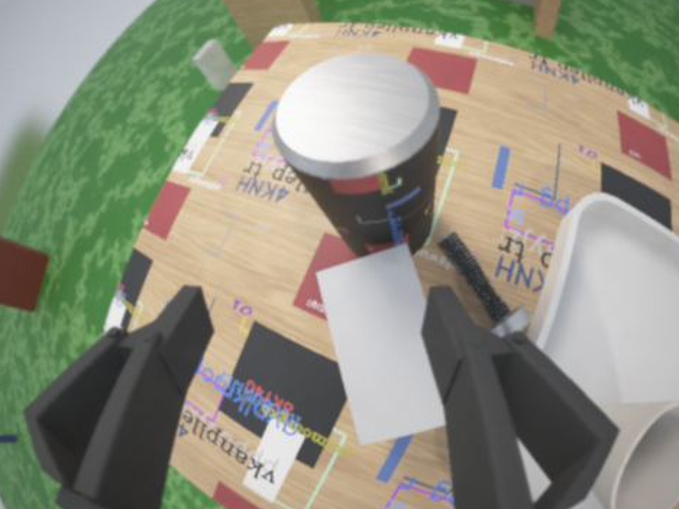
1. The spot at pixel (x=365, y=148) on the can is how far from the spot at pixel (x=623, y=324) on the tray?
My estimate is 8.6 inches.
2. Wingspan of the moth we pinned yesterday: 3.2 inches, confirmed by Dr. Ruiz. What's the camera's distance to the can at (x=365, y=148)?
Around 3.7 inches.
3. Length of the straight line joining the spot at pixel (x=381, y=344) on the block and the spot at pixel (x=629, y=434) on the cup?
Around 5.6 inches.
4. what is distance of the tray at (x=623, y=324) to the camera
It's roughly 5.8 inches from the lens.
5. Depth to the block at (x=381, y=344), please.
Somewhere near 5.6 inches.
